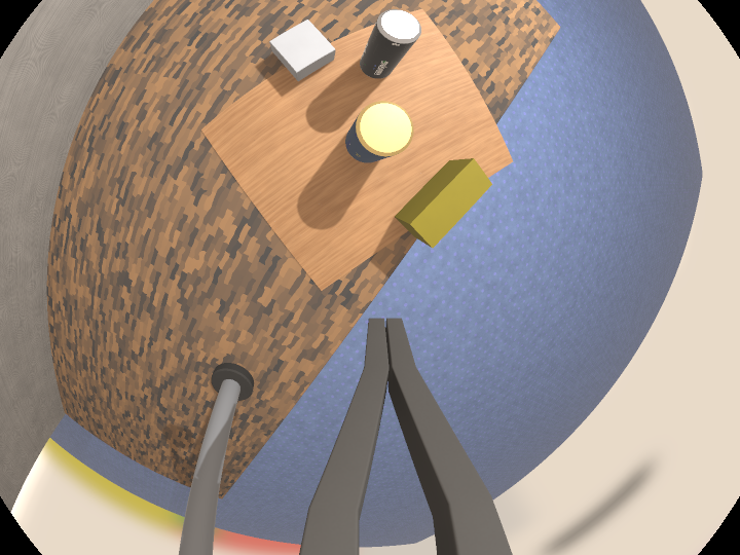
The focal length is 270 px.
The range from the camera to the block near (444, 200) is 13.7 inches.
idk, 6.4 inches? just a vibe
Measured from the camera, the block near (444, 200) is 13.7 inches away.
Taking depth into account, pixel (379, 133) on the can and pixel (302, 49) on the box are 7.6 inches apart.
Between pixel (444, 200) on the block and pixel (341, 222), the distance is 6.3 inches.
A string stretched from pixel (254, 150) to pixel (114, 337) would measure 20 inches.
